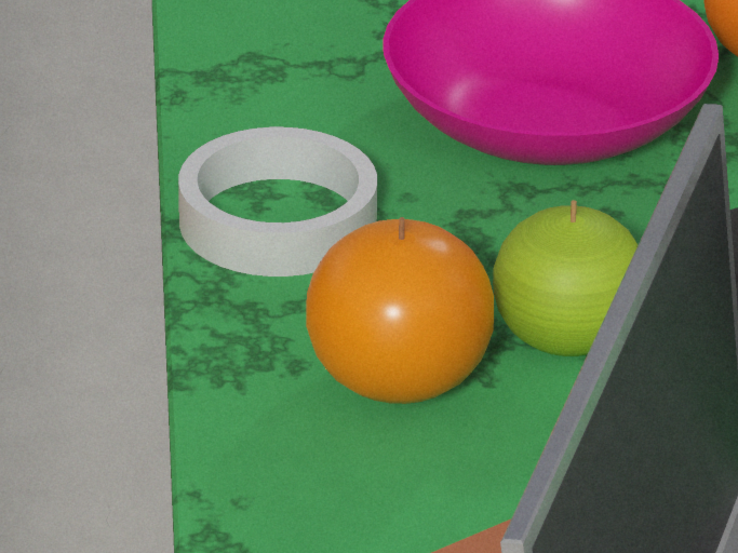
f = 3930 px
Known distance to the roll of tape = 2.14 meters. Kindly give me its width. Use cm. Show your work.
Distance from the camera = 214.0 cm (as stated)
Opposite edges: (179, 201), (376, 201)
Span in the image = 376 - 179 = 197 px
True span = distance from the camera · span in the image / focal length = 214.0 · 197 / 3930 = 10.7 cm
